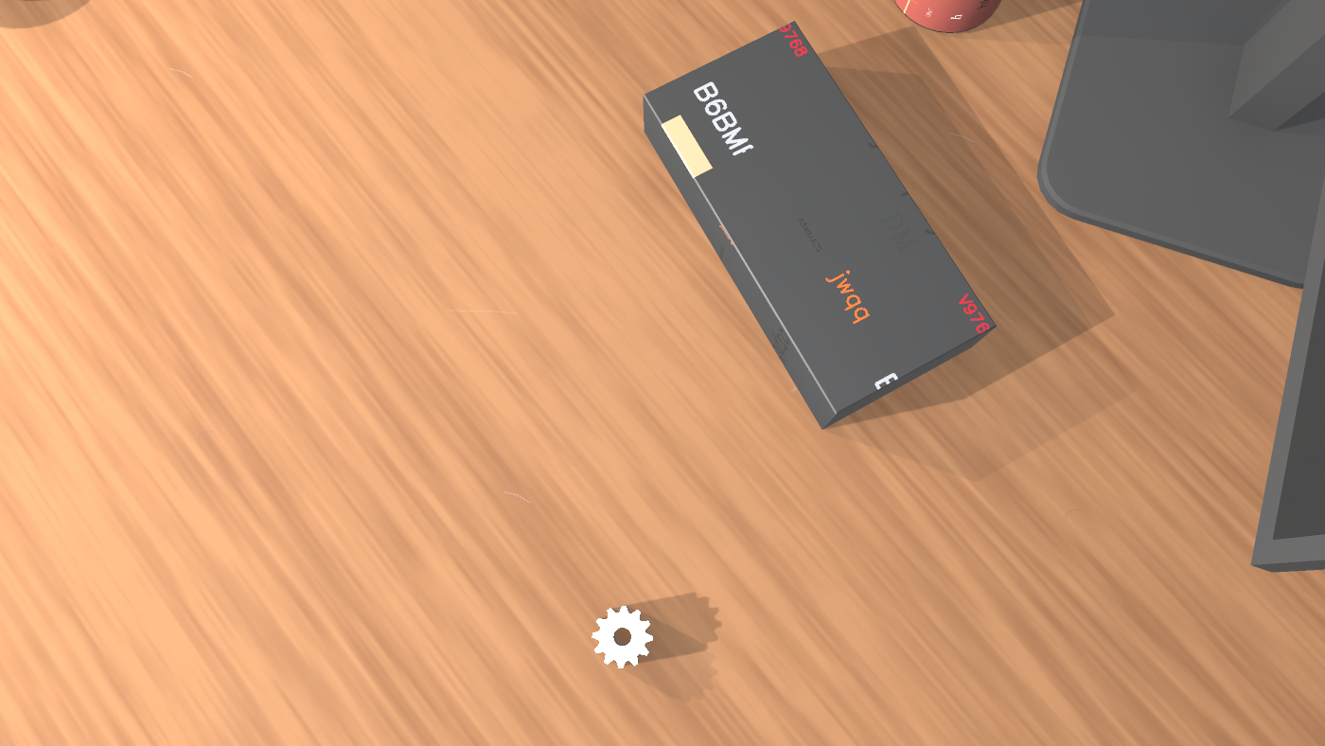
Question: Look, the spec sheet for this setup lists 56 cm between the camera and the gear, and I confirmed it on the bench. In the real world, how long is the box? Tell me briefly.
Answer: It's 24.9 cm long.

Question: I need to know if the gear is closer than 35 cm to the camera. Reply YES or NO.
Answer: NO

